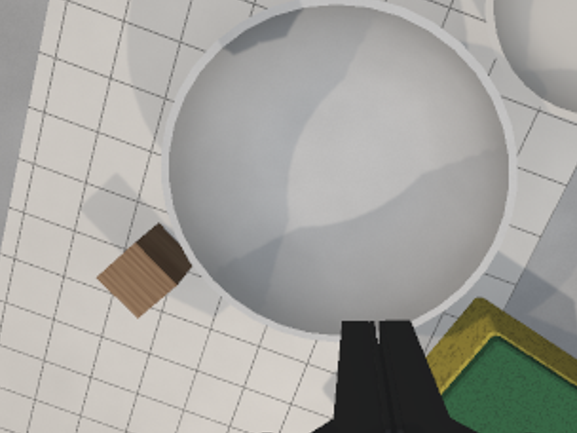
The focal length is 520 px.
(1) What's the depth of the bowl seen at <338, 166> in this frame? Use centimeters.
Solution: The bowl seen at <338, 166> has a depth from the camera of 22.1 cm.
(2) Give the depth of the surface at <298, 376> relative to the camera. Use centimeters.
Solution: Along the camera's viewing axis, the surface at <298, 376> is 26.2 cm out.
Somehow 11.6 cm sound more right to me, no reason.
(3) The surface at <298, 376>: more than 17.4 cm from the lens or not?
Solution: yes
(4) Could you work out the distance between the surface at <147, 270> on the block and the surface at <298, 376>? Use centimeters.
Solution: From the surface at <147, 270> on the block to the surface at <298, 376> it is 9.3 cm.
